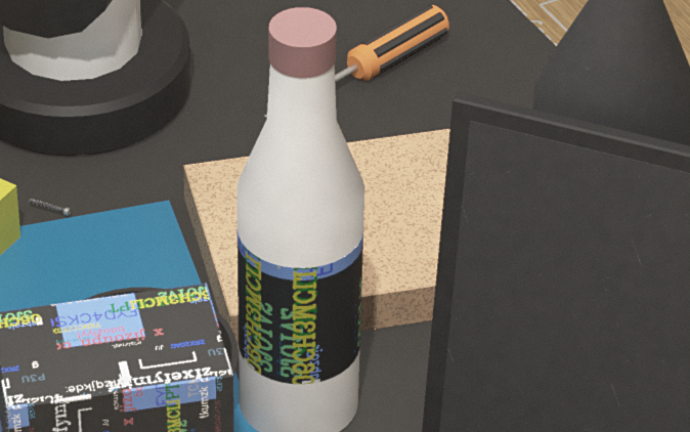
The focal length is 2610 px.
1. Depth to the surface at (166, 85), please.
About 57.5 inches
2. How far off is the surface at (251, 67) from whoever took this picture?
About 60.1 inches
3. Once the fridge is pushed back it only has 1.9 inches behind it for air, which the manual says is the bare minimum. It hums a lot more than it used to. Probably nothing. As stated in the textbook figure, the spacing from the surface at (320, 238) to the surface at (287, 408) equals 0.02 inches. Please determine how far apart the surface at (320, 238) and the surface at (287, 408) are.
I think there's been a mix-up: it looks like 4.4 inches, not 0.02 inches.
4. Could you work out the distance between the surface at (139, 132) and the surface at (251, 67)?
About 3.8 inches
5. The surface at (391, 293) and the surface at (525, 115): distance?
About 8.3 inches
